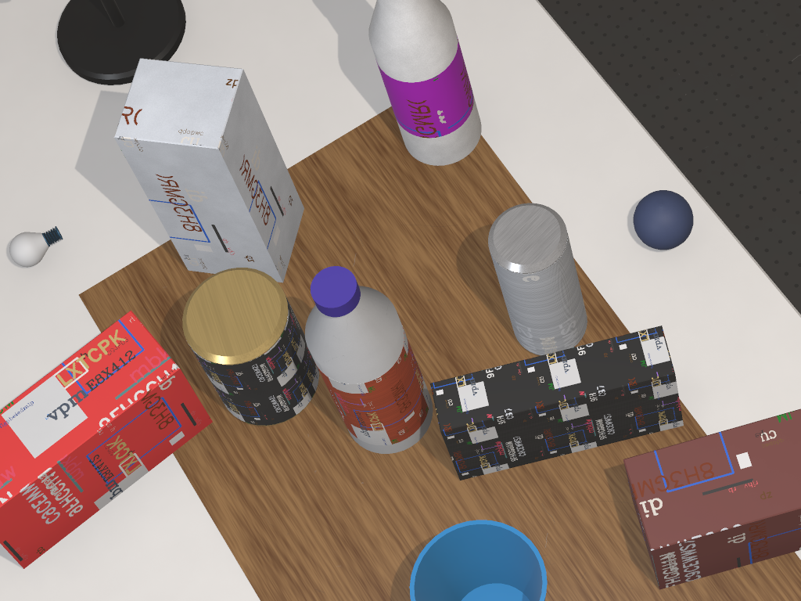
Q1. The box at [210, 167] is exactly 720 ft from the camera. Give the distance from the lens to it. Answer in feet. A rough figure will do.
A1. It looks closer to 5 ft, so I'd double-check that 720 ft.

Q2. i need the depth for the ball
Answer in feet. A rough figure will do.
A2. Approx. 5 ft.

